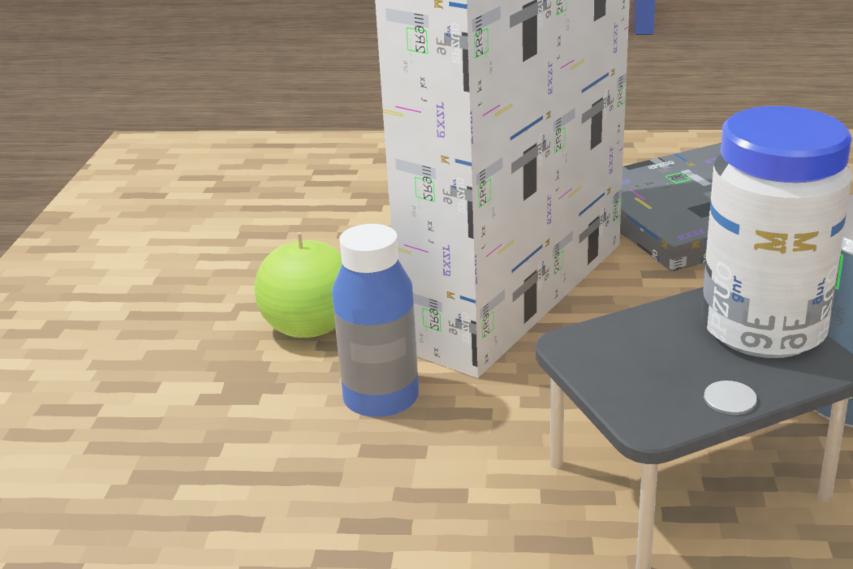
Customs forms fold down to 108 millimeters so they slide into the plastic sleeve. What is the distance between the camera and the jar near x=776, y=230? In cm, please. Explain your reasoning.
Real size ~ 11.6 cm
Edge pixels: (755, 356), (792, 107)
Size in pixels = sqrt((792 - 755)**2 + (356 - 107)**2) = 252 px
Focal length ~ 1080 px
Distance = focal length * real size / size in pixels = 1080 * 11.6 / 252 = 49.7 cm
